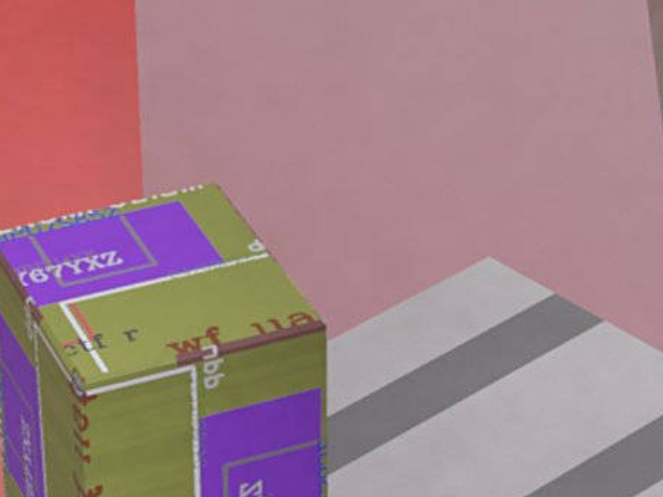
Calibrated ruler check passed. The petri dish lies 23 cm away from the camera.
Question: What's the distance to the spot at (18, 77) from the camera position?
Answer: 259.4 cm.

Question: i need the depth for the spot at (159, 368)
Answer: 46.4 cm.

